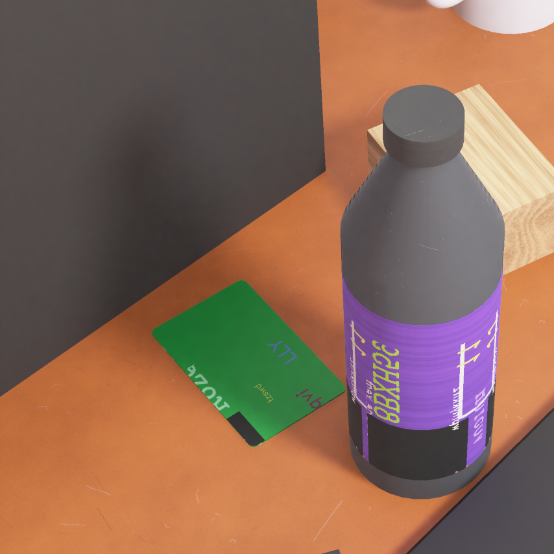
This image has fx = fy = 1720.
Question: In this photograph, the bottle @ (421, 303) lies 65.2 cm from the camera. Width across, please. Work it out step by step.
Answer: Distance = 65.2 cm (your figure)
Edge pixels: (342, 292), (501, 292)
Apparent span = 501 - 342 = 159 px
True span = distance * apparent span / focal length = 65.2 * 159 / 1720 = 6.0 cm
